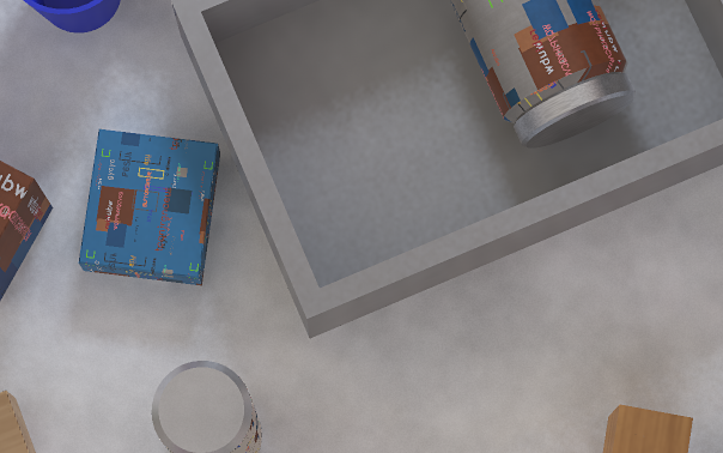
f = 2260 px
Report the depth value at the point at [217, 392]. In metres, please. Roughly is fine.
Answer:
1.19m
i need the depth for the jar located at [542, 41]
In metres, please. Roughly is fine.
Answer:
1.28m
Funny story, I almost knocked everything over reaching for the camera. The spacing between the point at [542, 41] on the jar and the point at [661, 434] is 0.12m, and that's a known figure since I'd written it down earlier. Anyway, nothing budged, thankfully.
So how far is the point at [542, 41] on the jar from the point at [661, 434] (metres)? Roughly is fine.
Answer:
0.12m
